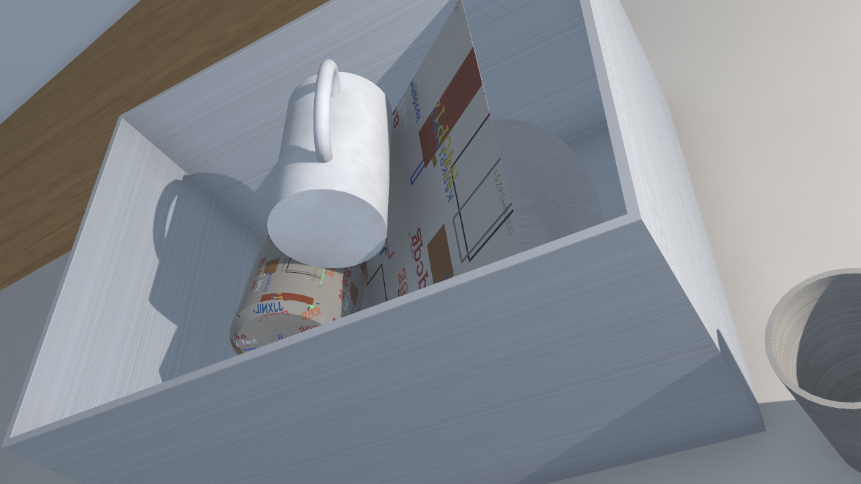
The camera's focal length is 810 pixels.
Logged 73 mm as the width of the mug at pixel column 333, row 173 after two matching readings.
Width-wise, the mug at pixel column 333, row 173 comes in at 73 mm.
